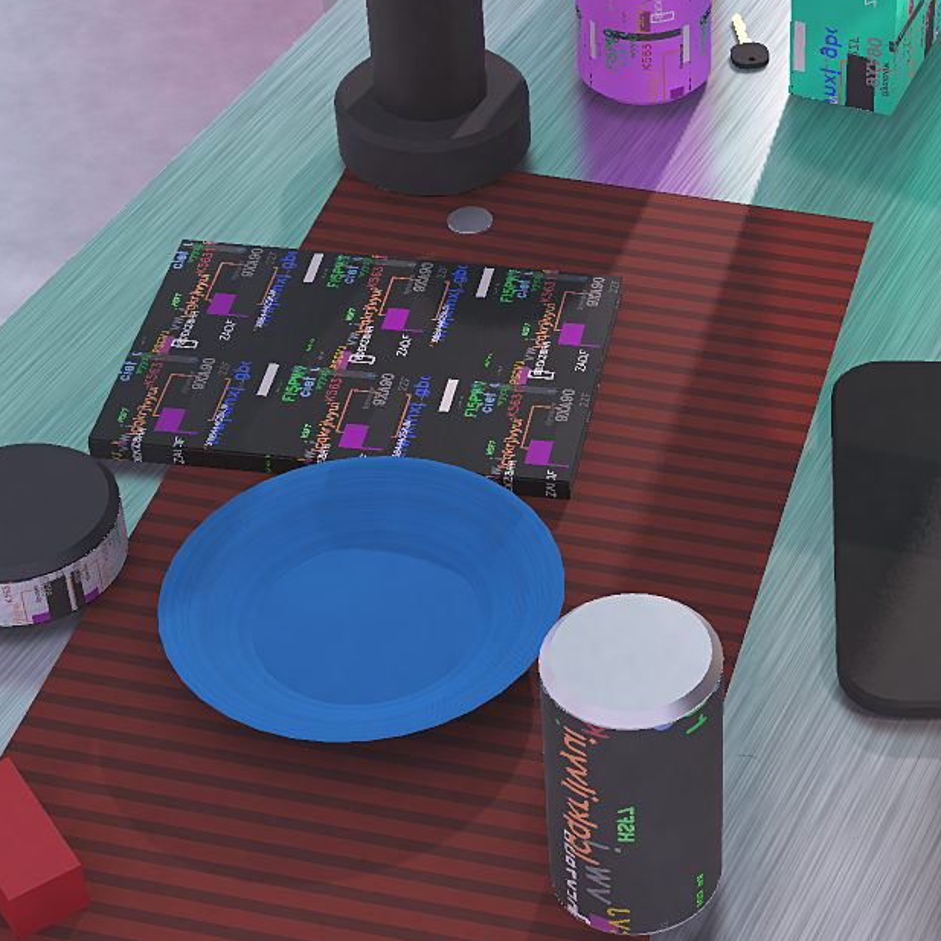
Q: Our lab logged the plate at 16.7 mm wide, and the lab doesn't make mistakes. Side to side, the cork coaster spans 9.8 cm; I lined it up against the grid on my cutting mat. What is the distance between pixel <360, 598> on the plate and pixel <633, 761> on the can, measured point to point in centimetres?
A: I get 23.6 cm.
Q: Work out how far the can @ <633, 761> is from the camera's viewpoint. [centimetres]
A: Roughly 94.7 cm.
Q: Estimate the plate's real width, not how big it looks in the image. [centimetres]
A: It looks closer to 16.7 cm, so I'd double-check that 16.7 mm.
